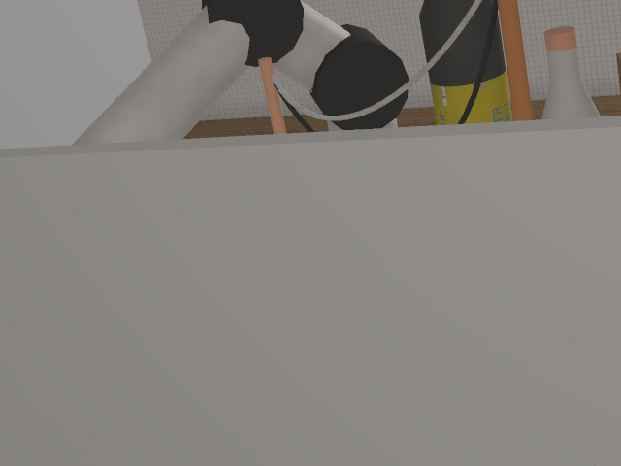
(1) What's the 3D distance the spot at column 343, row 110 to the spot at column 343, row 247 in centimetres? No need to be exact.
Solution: 66
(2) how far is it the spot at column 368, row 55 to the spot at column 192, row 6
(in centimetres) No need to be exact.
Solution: 69
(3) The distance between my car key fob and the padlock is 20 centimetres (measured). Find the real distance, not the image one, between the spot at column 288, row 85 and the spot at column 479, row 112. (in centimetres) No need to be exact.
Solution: 66
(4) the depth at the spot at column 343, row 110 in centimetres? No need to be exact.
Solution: 140
